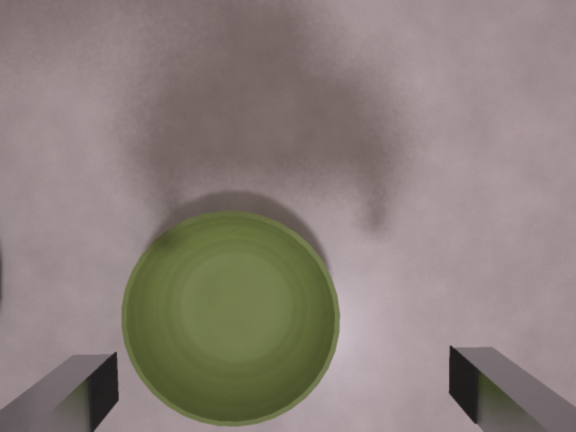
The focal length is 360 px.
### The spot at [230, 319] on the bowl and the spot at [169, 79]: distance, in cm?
The distance is about 15.6 cm.

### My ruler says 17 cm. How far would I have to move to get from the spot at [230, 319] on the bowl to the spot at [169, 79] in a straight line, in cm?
The stated value is 17 cm.

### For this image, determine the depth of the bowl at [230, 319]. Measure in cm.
It's 24.8 cm away.

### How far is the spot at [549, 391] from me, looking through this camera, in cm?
9.8 cm.

